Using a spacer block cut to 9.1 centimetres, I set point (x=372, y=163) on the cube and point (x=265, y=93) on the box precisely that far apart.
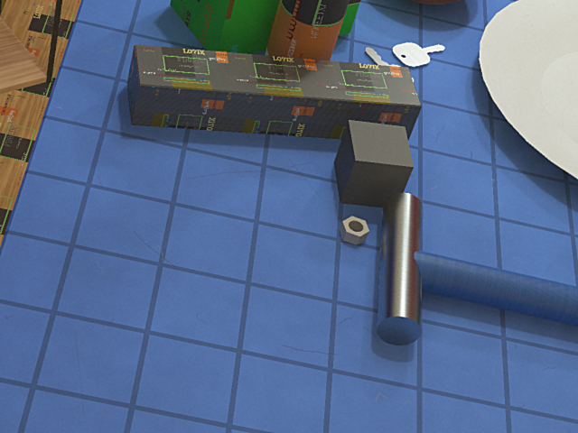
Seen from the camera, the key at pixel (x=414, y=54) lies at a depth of 103 centimetres.
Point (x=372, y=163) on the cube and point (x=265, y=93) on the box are 9.1 centimetres apart.
